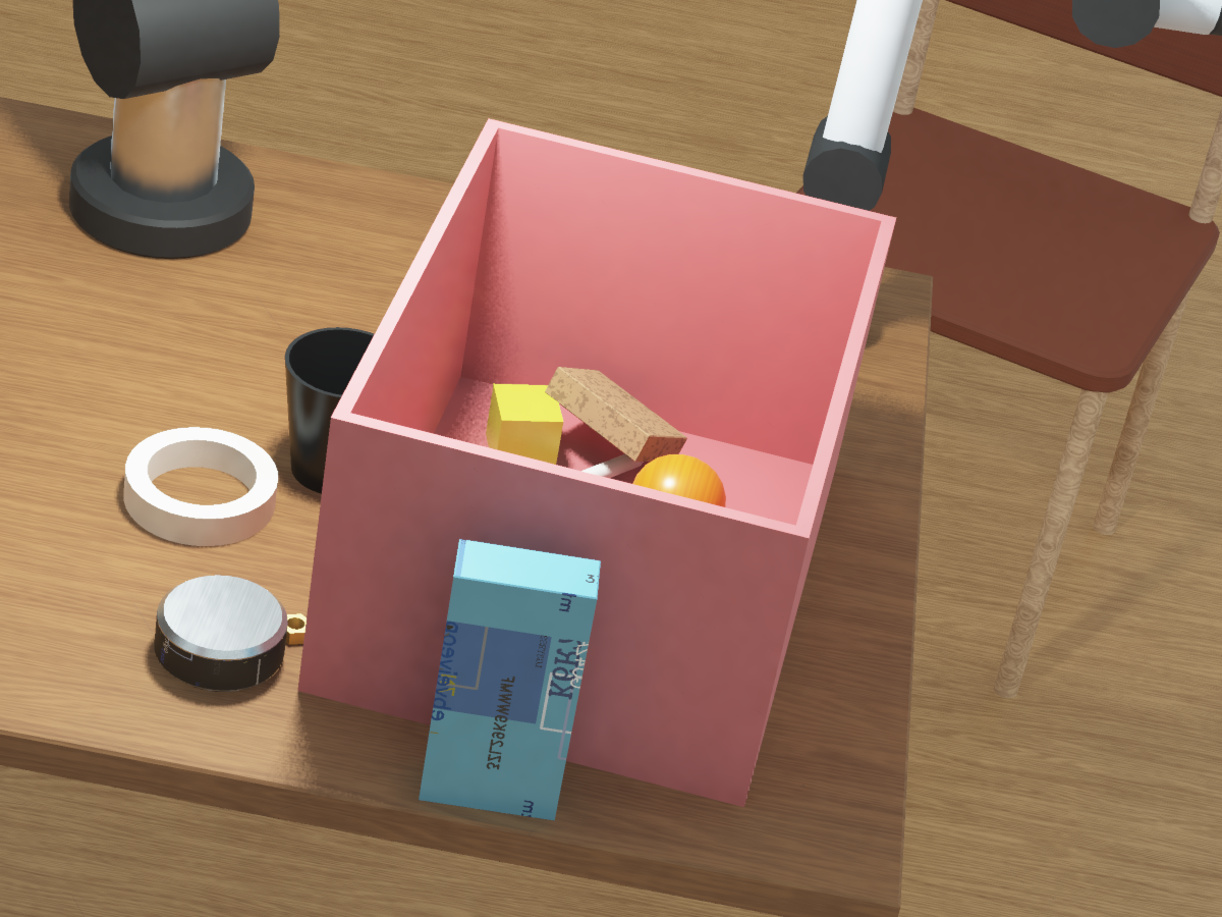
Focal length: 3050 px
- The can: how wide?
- 0.08 m
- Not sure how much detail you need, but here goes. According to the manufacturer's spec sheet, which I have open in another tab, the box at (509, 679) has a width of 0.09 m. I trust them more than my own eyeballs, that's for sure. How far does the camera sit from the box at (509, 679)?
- 1.94 m
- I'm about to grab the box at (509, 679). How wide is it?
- 0.09 m
